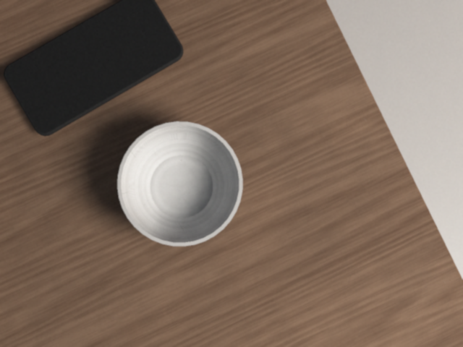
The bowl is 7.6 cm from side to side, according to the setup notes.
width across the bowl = 7.6 cm.
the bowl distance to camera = 53.4 cm.
